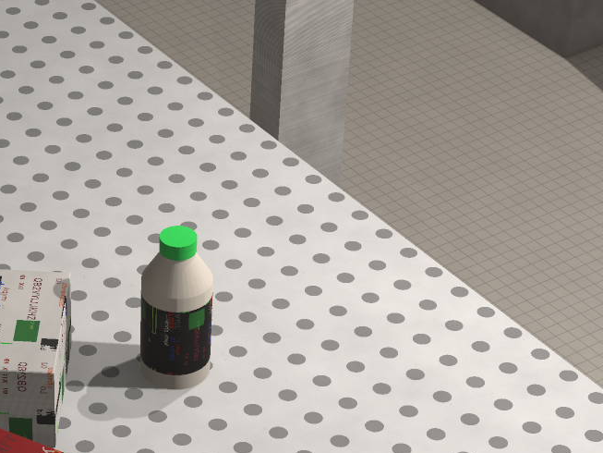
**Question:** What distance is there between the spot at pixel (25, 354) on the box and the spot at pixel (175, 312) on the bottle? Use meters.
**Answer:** 0.13 m

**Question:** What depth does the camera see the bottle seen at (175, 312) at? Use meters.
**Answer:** 1.89 m

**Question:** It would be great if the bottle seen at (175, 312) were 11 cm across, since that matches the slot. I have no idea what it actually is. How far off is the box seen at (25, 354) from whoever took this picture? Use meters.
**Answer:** 1.86 m

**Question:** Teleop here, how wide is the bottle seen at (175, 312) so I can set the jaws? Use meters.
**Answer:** 0.06 m

